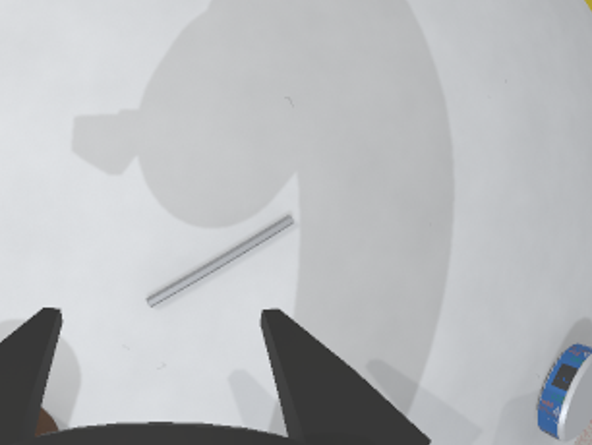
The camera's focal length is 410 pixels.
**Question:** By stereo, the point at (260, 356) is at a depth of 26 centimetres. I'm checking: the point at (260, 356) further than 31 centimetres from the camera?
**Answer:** no

